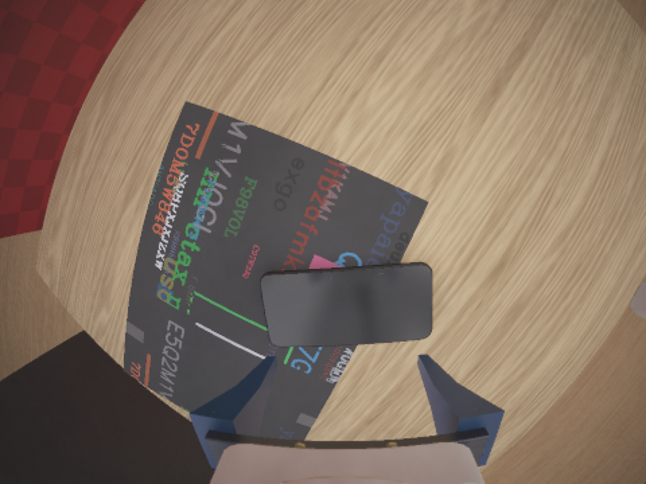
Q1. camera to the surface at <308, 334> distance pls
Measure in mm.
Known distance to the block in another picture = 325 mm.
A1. 271 mm

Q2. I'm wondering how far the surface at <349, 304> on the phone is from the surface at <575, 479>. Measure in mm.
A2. 2626 mm

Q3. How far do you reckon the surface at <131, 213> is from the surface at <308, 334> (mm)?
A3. 227 mm

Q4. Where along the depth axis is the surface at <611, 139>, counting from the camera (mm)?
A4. 209 mm

